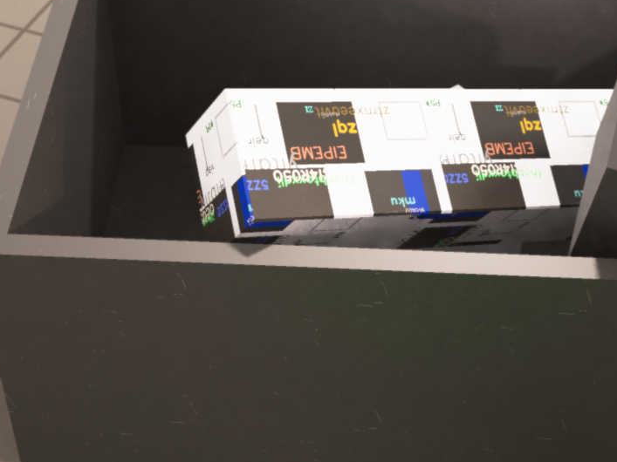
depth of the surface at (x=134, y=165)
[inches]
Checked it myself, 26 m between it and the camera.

I think there's been a mix-up: it looks like 26.2 in, not 26 m.

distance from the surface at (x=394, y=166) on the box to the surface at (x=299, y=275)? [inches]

Around 2.3 in

